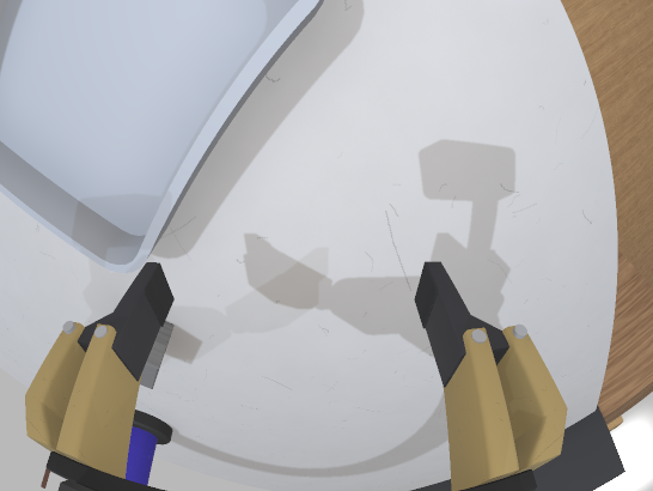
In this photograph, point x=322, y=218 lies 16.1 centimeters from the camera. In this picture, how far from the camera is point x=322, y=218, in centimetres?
It's 16.1 cm, as stated.

